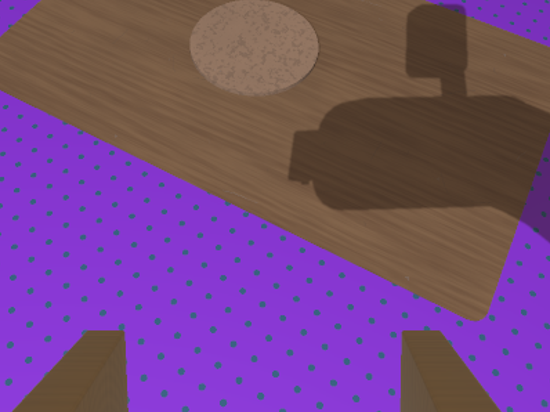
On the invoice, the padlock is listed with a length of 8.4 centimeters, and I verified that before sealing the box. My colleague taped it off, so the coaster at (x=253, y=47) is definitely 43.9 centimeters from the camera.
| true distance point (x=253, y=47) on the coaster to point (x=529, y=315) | 24.7 centimeters |
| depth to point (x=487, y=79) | 44 centimeters |
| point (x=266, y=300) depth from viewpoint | 35 centimeters |
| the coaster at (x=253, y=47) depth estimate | 43.9 centimeters |
